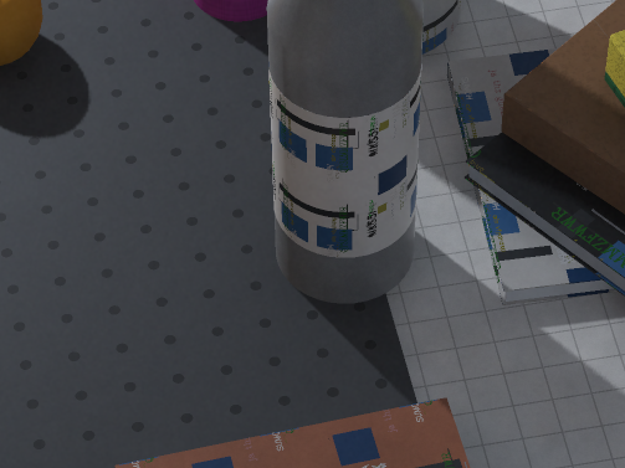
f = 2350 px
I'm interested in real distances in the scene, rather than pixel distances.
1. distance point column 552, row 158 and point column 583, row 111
~3.2 cm
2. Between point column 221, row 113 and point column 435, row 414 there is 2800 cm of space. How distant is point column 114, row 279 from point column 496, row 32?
~28.3 cm
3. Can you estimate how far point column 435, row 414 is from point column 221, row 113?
Roughly 25.7 cm. The 2800 cm figure must have the wrong number or unit.
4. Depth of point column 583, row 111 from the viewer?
~127.2 cm
